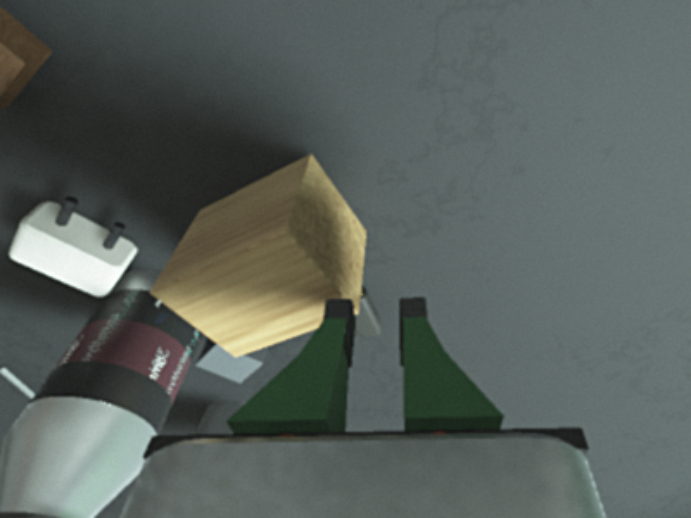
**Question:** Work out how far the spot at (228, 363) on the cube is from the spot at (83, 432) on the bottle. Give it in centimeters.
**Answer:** 7.6

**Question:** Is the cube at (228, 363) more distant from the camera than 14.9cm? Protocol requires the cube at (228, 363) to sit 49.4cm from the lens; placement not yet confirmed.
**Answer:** Yes.

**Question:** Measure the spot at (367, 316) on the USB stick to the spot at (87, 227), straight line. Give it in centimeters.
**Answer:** 13.6

